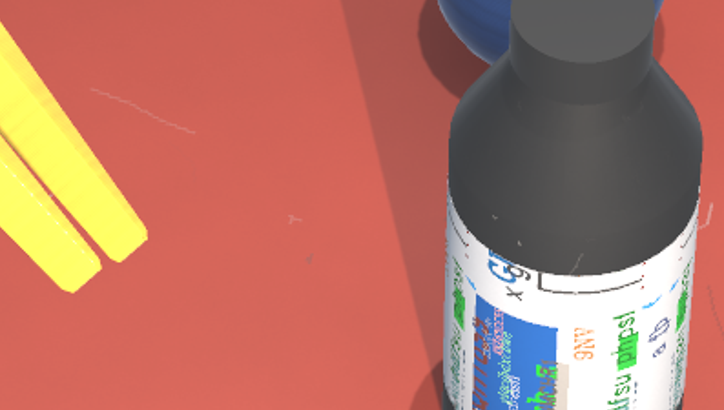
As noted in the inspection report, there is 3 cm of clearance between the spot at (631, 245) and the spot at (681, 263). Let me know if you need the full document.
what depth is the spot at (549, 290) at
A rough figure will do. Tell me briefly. It's 148 cm away.
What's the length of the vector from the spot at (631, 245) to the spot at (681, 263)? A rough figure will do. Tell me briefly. Straight line: 3 cm.
